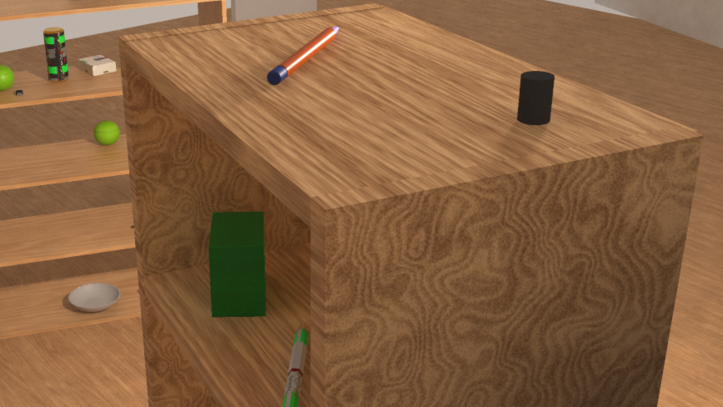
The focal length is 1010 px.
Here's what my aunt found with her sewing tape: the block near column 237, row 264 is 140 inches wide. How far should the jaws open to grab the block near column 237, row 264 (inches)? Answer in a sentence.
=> It looks closer to 1.5 inches, so I'd double-check that 140 inches.
